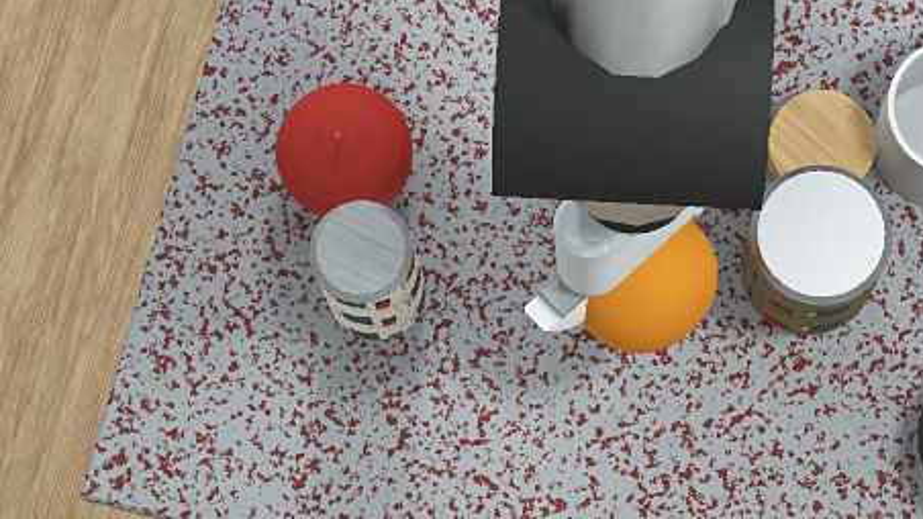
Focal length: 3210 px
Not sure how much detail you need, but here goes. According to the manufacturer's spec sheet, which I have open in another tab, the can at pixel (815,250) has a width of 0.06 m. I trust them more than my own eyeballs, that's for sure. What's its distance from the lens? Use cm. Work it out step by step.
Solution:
Real span ≈ 6.0 cm (given)
Edges: (752, 219), (877, 281)
Apparent span = √((877 − 752)² + (281 − 219)²) = 140 px
Depth = focal length × real span / apparent span = 3210 × 6.0 / 140 = 137.6 cm
